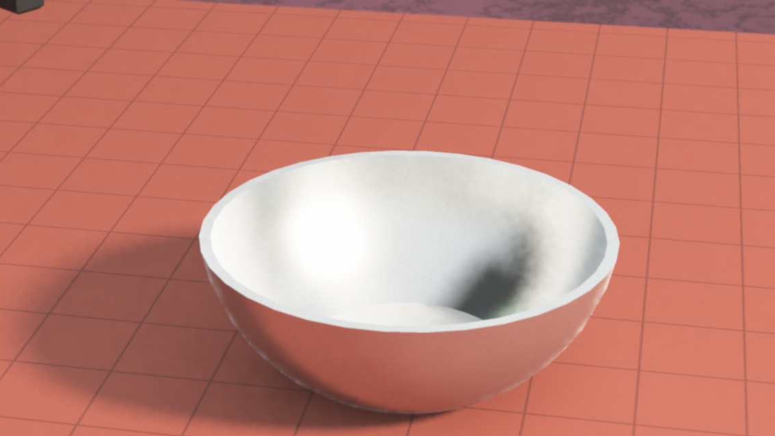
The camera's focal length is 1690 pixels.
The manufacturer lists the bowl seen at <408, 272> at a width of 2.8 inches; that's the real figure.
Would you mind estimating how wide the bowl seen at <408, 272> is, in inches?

2.8 inches wide.

